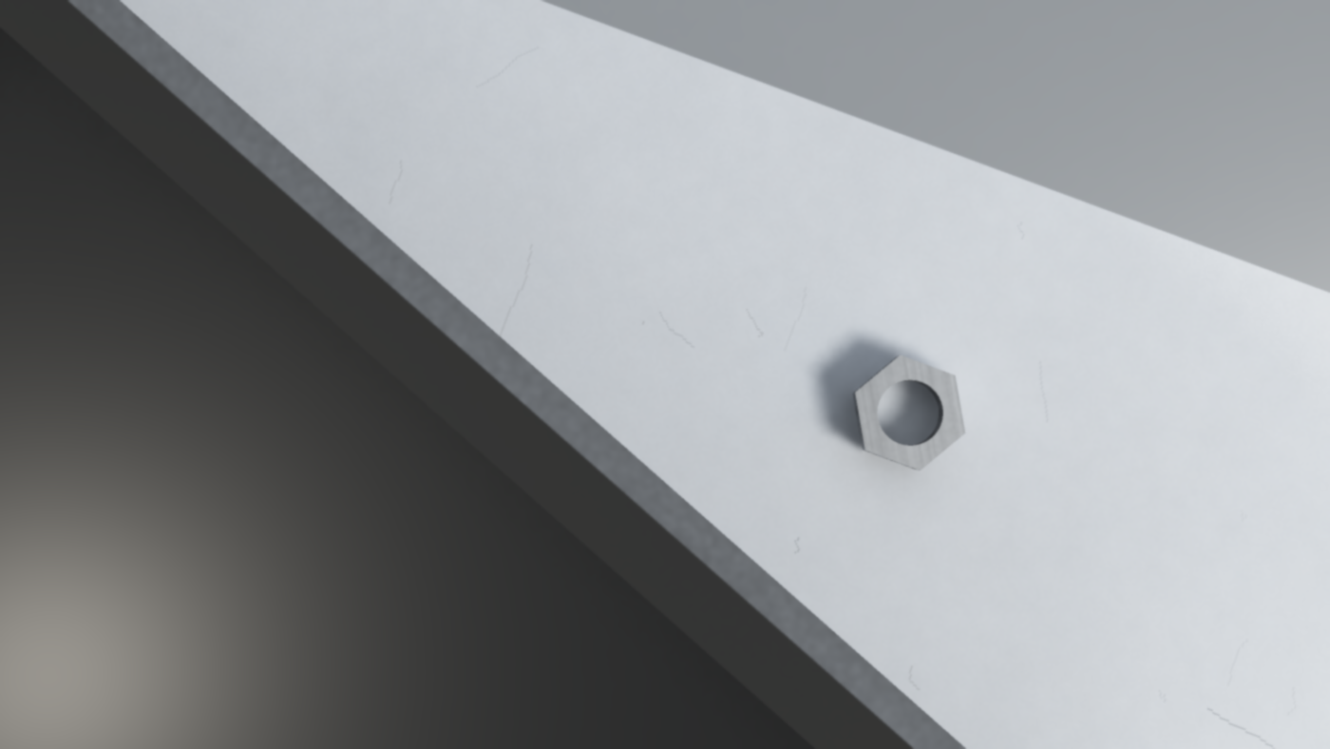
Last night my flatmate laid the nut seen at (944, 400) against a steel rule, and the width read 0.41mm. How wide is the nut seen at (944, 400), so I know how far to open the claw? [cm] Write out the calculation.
0.41mm can't be right, so I'll go by the picture.
Depth ≈ 44.6 cm
Opposite edges: (854, 392), (964, 433)
Apparent span = √((964 − 854)² + (433 − 392)²) = 117 px
Focal length ≈ 2830 px
Real span = depth × apparent span / focal length = 44.6 × 117 / 2830 = 1.8 cm
